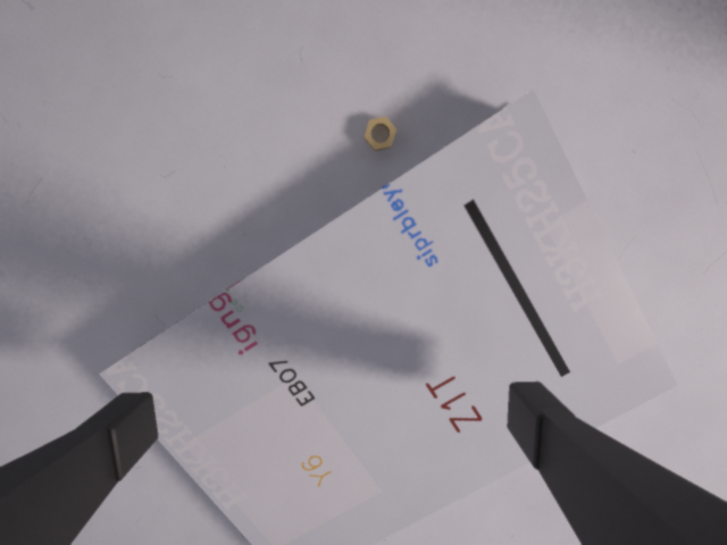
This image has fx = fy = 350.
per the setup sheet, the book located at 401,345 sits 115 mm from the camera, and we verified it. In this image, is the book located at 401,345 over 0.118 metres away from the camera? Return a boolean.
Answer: false
